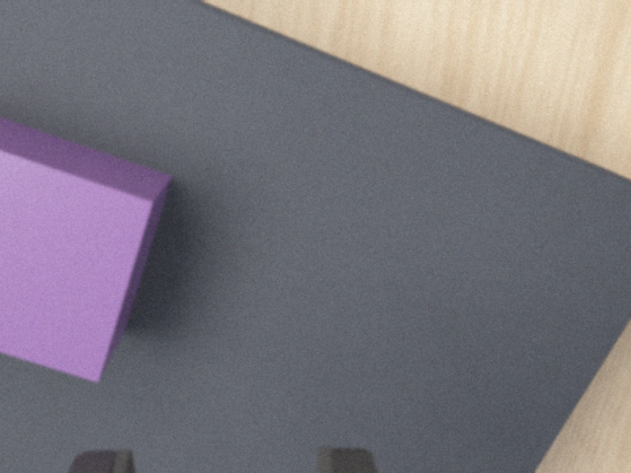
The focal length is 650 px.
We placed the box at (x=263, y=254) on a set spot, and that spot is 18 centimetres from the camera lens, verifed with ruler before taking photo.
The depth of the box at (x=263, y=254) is 18 centimetres.
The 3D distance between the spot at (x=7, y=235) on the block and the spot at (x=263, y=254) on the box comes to 6.6 centimetres.
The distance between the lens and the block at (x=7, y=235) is 14.7 centimetres.
